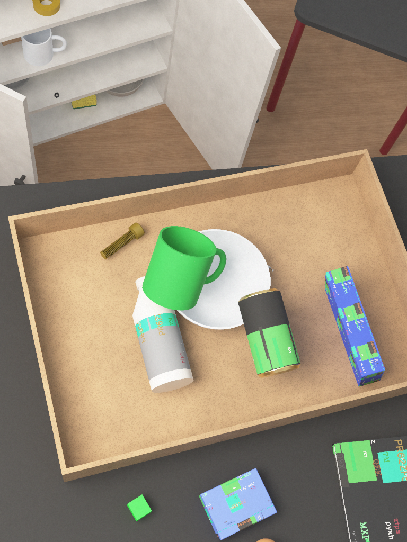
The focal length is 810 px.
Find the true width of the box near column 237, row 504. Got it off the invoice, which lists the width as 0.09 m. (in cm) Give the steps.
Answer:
True size = 9.0 cm, as given
No estimate is needed, so the answer is 9.0 cm.
